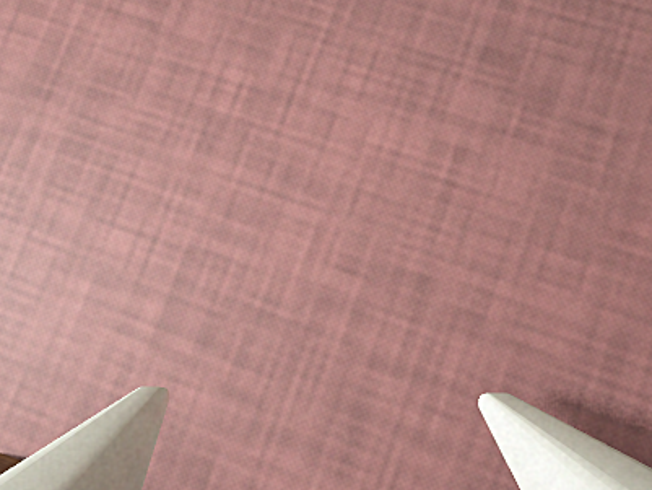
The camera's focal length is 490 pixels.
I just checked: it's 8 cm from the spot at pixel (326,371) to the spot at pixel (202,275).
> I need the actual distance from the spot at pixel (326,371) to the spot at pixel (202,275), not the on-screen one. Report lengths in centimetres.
I get 8 cm.
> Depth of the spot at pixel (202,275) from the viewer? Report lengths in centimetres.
25 cm from the camera.
